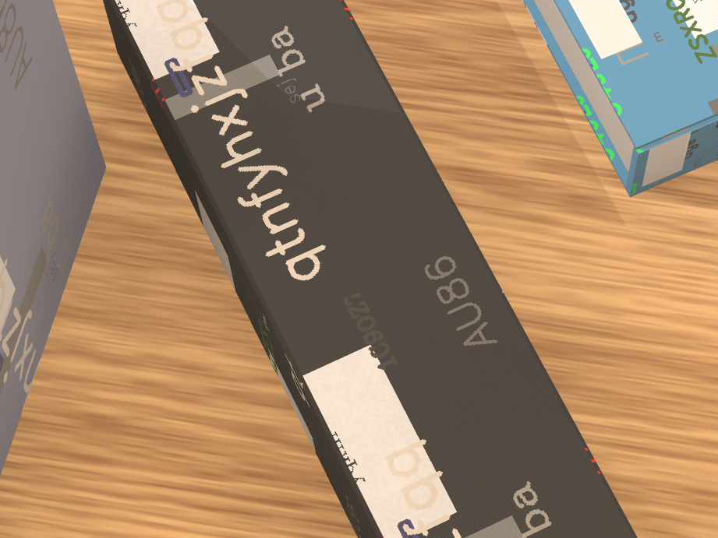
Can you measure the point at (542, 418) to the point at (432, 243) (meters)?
0.039
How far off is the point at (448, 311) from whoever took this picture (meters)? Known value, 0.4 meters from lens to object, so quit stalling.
0.4
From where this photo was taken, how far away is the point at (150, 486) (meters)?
0.427
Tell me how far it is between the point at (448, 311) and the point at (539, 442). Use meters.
0.03
